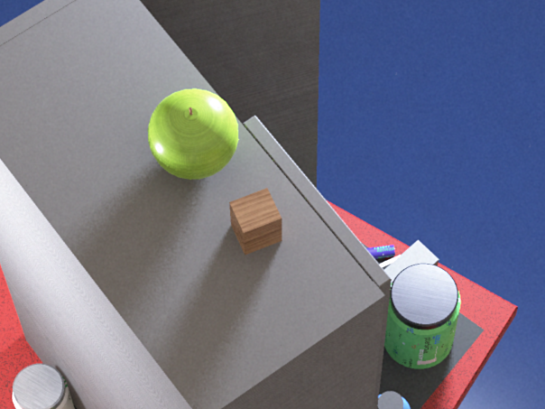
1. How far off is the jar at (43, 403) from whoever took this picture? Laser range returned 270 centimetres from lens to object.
270 centimetres.
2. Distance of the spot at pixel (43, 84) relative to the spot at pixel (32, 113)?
Approx. 4 centimetres.
